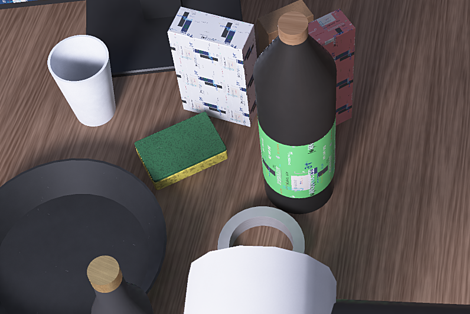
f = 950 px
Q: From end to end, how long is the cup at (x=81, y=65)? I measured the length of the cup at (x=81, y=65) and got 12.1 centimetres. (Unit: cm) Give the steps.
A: Actual size ≈ 12.1 cm (your figure)
Answer: 12.1 cm
